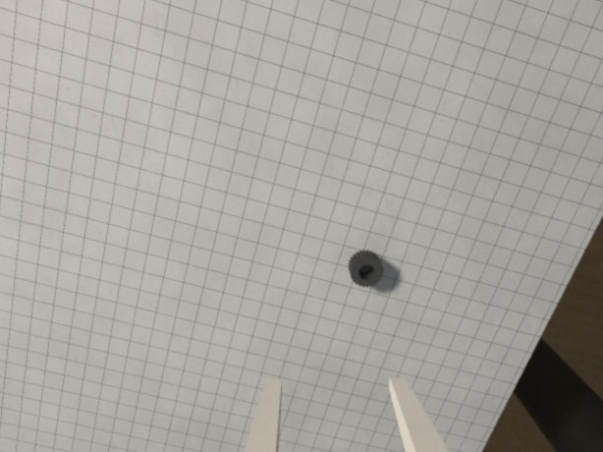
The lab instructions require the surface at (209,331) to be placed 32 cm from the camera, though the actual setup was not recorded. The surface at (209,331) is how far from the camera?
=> 36.9 cm
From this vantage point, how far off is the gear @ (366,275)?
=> 34.6 cm
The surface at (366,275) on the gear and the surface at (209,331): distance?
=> 14.1 cm
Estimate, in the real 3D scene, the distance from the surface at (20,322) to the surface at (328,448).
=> 29.4 cm
